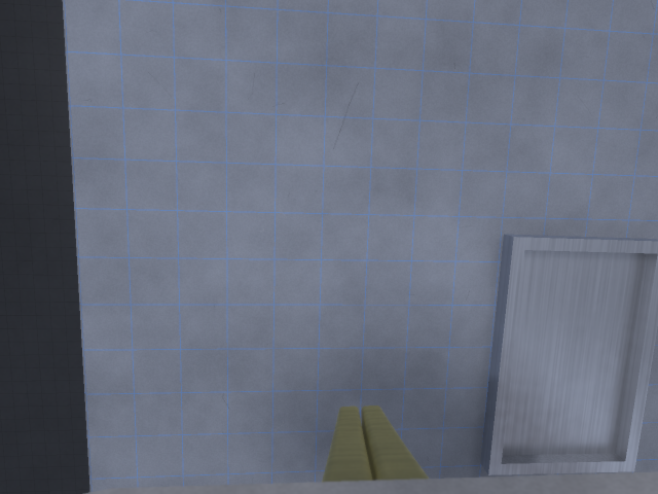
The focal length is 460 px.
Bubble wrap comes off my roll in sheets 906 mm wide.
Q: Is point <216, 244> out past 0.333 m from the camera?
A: no
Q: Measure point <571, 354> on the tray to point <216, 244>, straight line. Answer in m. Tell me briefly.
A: Roughly 0.198 m in a straight line.
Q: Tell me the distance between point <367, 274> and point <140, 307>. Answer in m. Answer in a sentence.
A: That's roughly 0.114 m.
